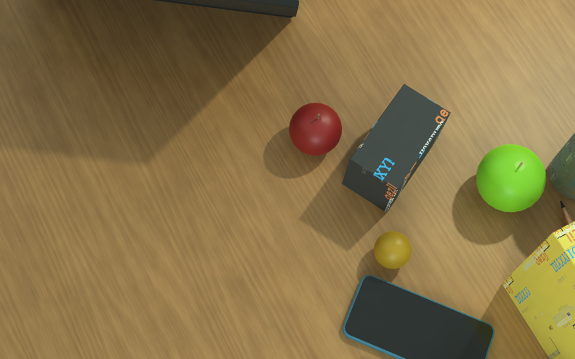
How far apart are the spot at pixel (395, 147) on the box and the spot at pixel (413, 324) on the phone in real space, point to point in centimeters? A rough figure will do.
20cm.
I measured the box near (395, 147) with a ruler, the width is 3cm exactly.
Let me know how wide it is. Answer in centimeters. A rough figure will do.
3cm.
